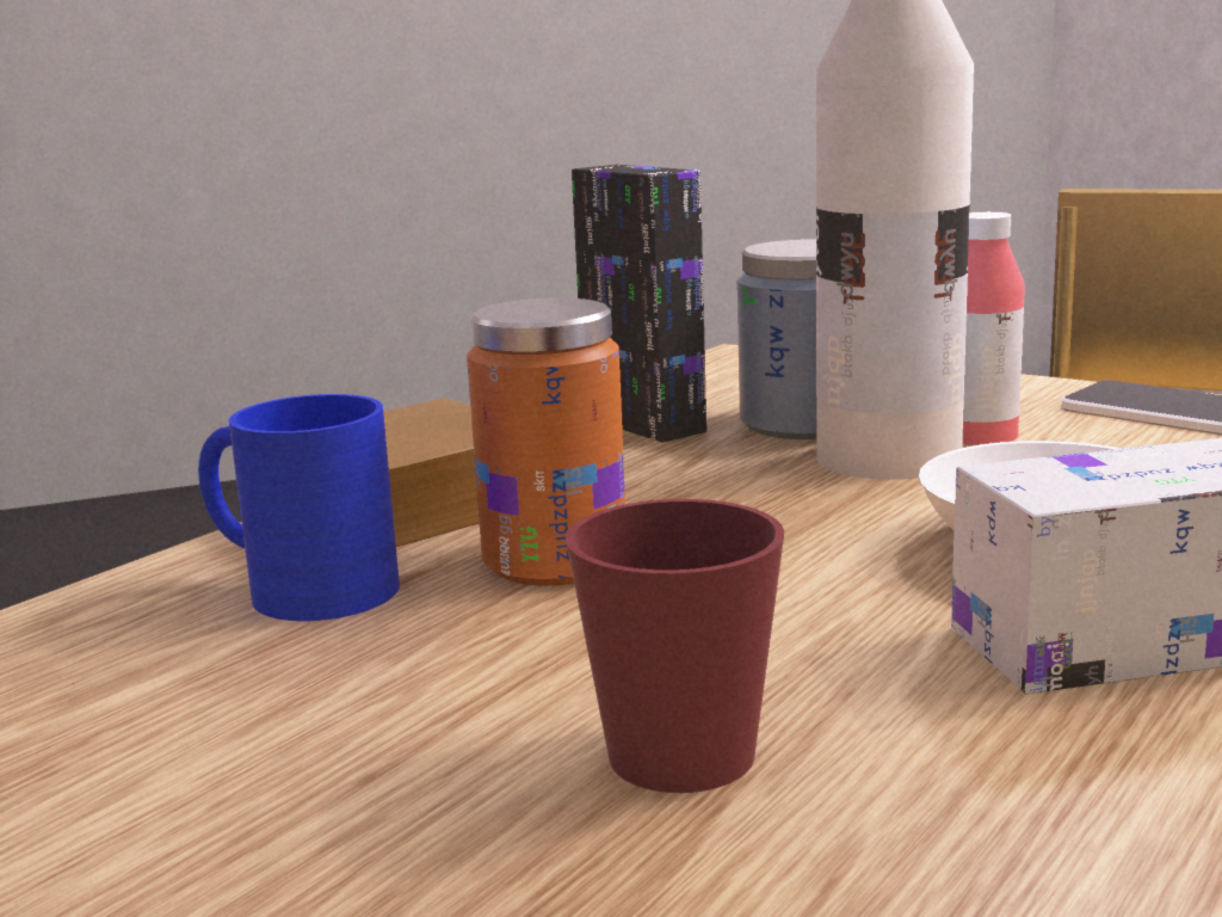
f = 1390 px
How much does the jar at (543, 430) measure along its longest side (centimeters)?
14

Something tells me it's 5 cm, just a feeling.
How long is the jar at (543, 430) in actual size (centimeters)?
14

